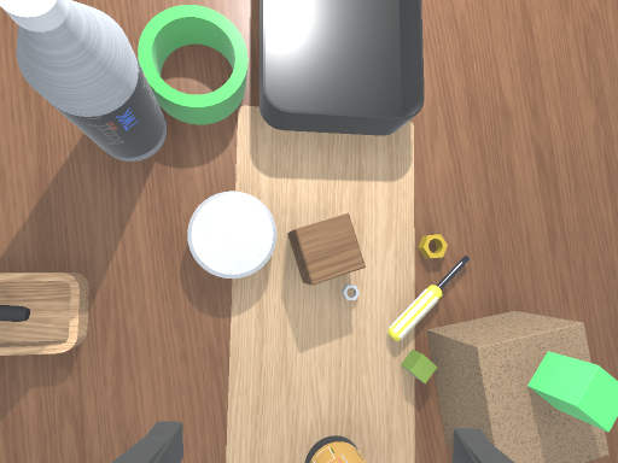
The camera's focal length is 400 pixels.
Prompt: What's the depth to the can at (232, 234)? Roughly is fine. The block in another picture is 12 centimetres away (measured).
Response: about 38 centimetres

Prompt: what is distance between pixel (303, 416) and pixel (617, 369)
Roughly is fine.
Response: about 39 centimetres

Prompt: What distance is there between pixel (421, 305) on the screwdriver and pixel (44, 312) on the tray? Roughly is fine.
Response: about 38 centimetres

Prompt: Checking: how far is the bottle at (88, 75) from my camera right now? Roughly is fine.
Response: about 25 centimetres

